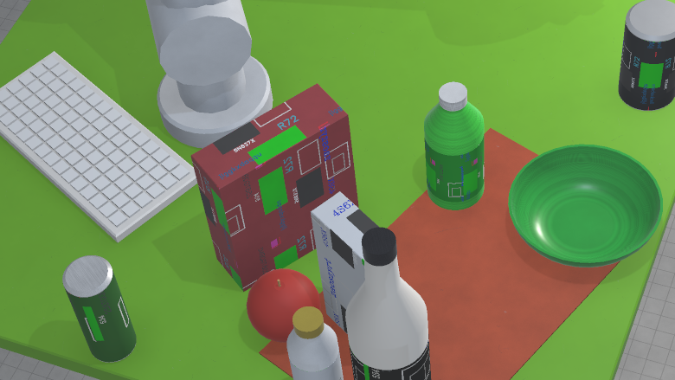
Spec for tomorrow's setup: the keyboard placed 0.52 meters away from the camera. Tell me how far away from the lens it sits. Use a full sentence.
Seen from the camera, the keyboard lies at a depth of 1.75 meters.
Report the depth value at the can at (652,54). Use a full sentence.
The distance from the camera to the can at (652,54) is 1.6 meters.
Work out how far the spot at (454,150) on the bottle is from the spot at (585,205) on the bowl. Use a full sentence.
A straight line from the spot at (454,150) on the bottle to the spot at (585,205) on the bowl would be 0.17 meters long.
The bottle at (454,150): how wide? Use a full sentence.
The physical width of the bottle at (454,150) comes out to 0.06 meters.
